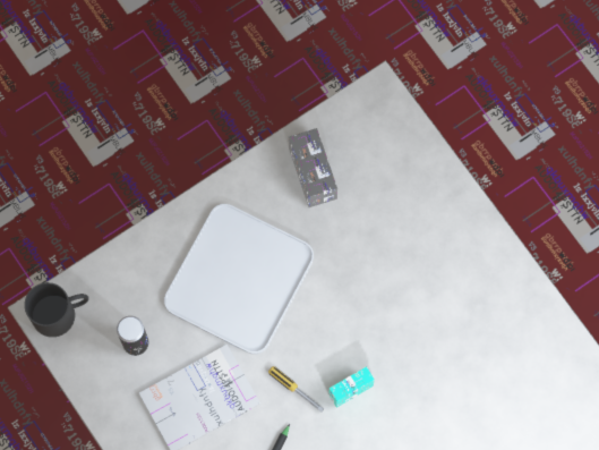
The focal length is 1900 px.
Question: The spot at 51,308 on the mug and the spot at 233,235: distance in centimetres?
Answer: In the real scene, the spot at 51,308 on the mug and the spot at 233,235 are separated by 40 centimeters, point to point.

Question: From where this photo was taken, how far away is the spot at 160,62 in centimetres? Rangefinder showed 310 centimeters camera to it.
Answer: The camera is separated from the spot at 160,62 by 310 centimeters.

